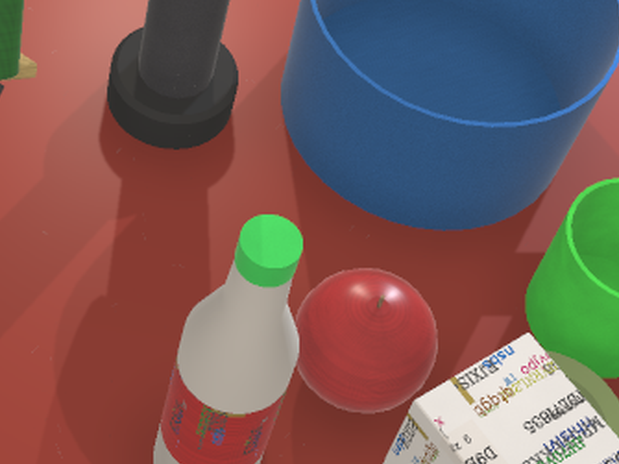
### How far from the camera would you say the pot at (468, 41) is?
about 122.4 centimeters

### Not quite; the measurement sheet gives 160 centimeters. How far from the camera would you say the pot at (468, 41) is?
160 centimeters

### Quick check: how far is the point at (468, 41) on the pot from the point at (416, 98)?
about 8.7 centimeters

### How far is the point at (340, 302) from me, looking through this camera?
about 131.5 centimeters

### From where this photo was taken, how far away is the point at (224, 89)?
about 146.8 centimeters

